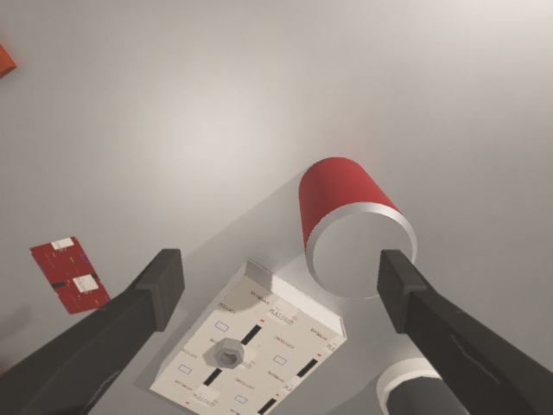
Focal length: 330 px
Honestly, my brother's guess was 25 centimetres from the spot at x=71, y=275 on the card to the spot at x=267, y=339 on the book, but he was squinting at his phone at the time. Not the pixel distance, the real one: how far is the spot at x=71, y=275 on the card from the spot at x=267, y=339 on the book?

21.5 centimetres

